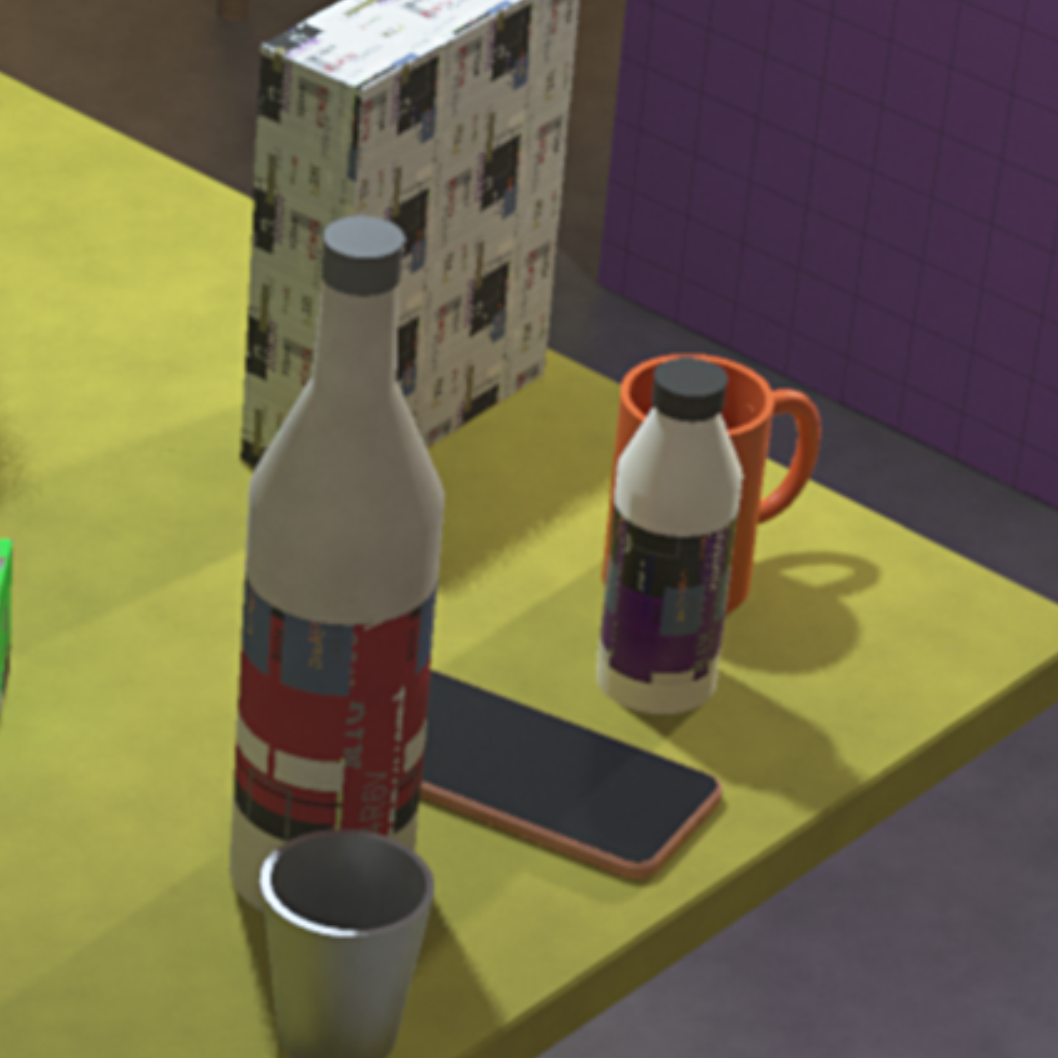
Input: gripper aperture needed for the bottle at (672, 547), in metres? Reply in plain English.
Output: That'd be about 0.05 m.
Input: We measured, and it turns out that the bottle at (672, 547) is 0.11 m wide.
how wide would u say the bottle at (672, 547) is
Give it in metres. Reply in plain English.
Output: 0.11 m
